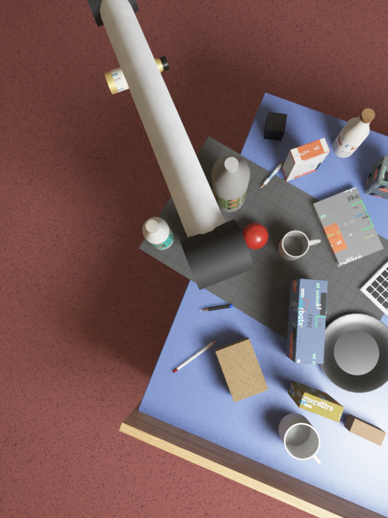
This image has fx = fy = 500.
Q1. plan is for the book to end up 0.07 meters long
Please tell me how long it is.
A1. 0.18 meters

